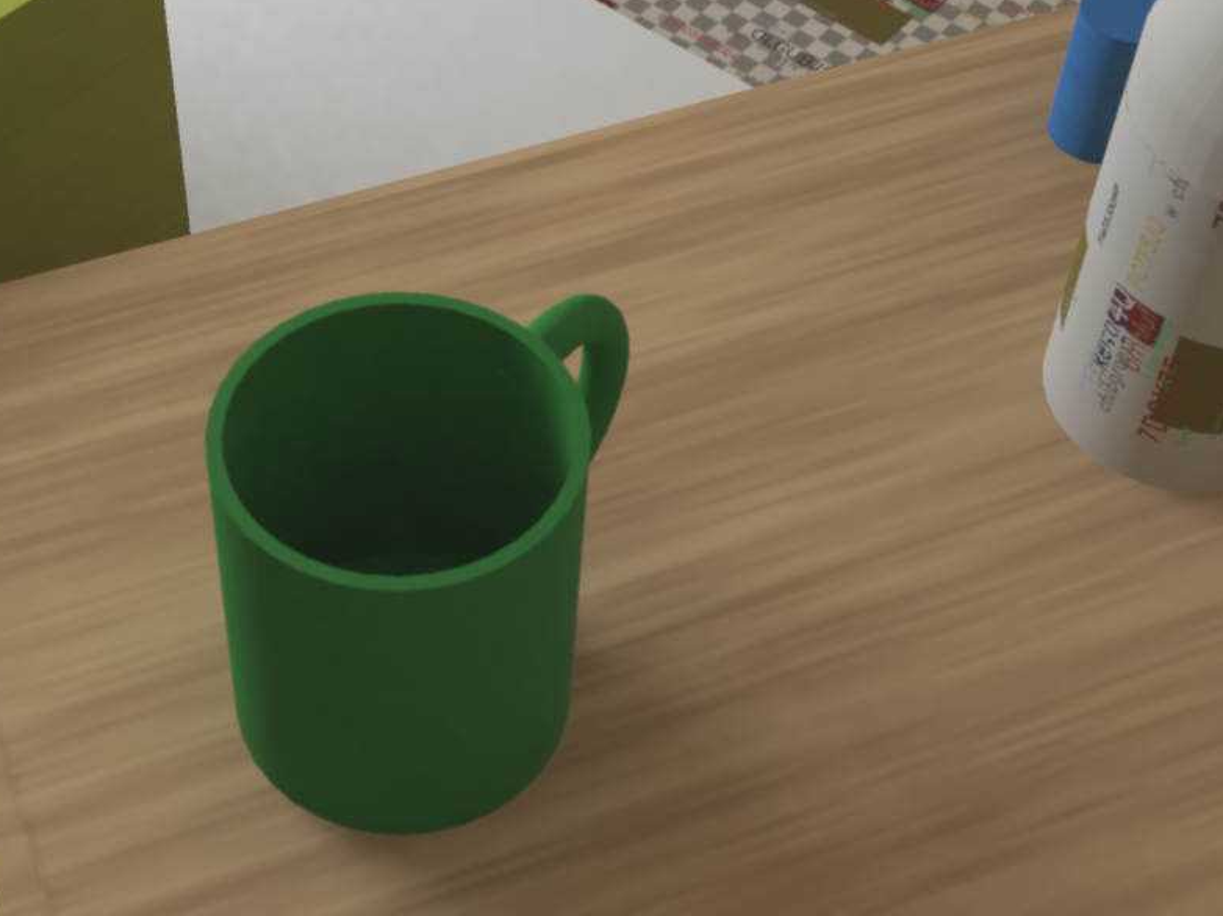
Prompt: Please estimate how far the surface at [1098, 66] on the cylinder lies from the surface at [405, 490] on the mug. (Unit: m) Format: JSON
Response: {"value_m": 0.212}

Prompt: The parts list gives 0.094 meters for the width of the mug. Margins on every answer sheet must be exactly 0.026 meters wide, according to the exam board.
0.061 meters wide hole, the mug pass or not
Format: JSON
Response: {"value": false}

